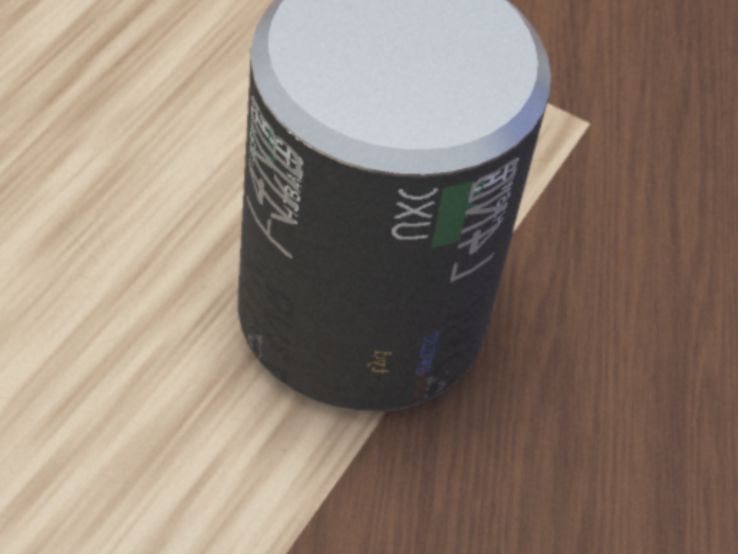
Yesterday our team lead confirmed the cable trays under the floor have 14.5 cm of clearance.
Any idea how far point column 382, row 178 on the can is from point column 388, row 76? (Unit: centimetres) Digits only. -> 2.7
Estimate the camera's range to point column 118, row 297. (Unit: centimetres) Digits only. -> 46.1
